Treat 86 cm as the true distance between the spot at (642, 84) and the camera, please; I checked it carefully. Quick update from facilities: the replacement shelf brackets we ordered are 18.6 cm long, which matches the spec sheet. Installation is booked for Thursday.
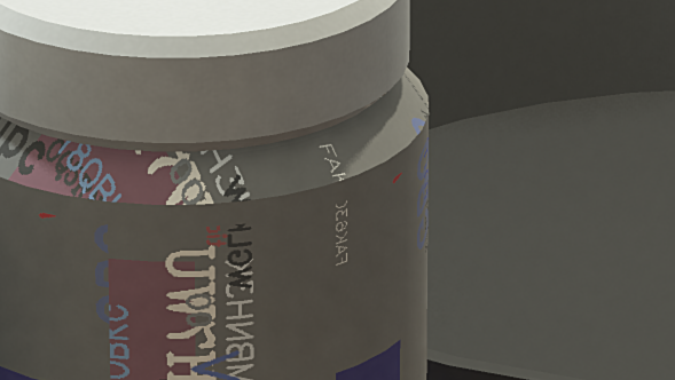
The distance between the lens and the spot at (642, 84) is 86 cm.
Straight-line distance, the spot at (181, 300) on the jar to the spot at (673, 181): 24.4 cm.
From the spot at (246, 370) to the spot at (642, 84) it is 27.2 cm.
